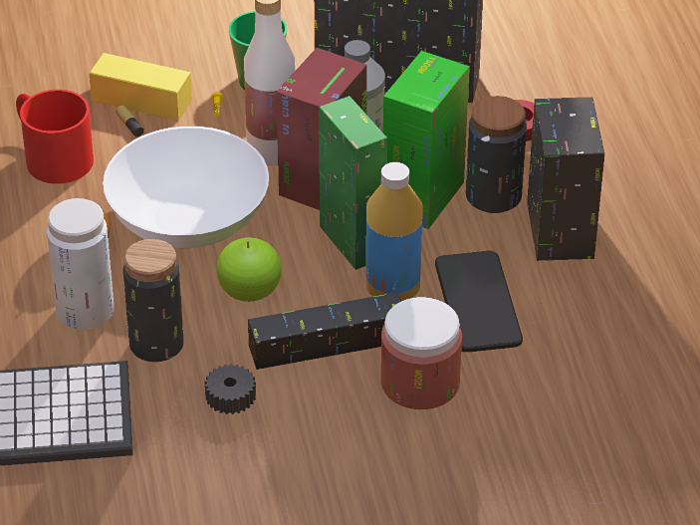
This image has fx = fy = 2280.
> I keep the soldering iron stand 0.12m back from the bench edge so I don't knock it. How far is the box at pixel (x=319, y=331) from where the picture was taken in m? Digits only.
2.5
